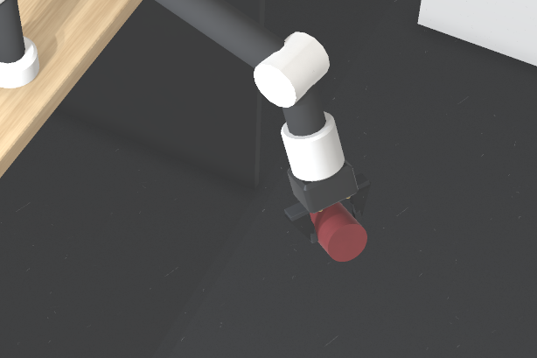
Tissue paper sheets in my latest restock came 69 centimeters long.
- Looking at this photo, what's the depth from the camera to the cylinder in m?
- 1.47 m
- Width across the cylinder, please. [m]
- 0.06 m
